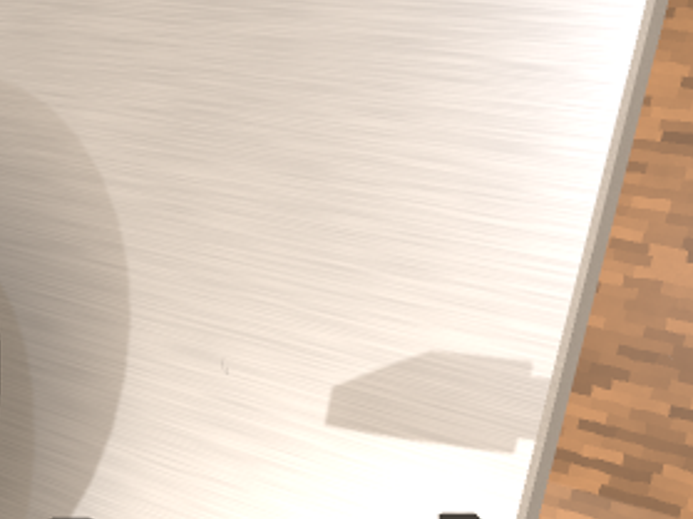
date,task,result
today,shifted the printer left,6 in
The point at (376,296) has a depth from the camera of 7.5 in.
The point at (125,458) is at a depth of 8.4 in.
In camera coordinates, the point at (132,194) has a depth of 9.3 in.
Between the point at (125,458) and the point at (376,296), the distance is 3.7 in.
